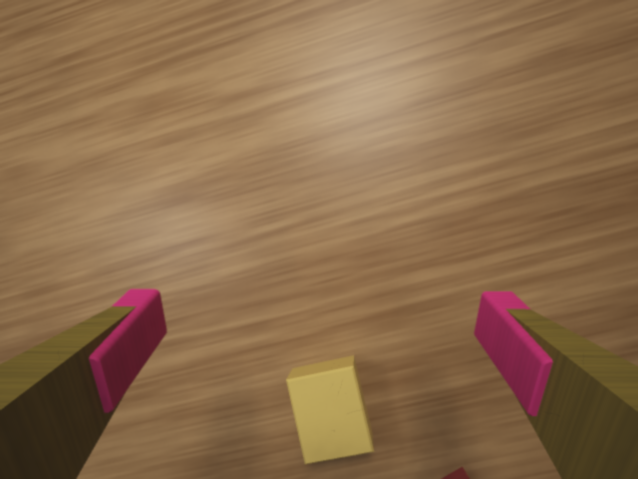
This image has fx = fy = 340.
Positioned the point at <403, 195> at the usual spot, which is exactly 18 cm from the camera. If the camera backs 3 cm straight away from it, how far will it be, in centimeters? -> It works out to 21 cm.
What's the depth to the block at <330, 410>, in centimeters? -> That's 15.9 cm.
